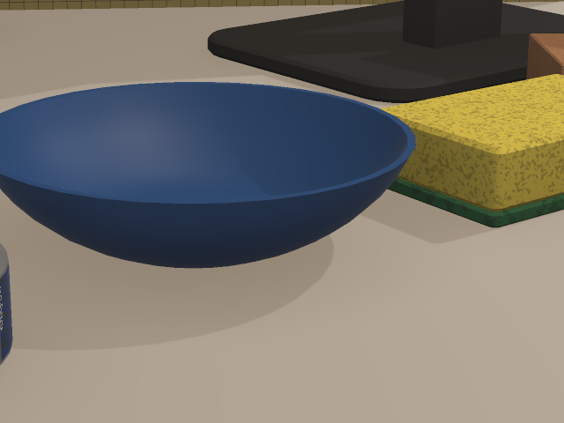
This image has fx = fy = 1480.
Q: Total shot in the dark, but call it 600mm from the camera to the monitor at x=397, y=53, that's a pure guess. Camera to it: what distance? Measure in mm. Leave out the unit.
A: 812
